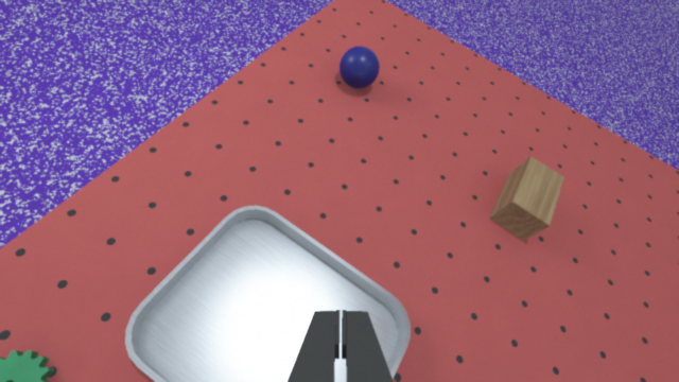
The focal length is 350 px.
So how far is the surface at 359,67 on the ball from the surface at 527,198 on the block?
26.9 cm
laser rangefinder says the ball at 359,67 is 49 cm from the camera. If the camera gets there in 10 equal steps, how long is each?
4.9 cm
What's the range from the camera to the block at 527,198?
43.5 cm
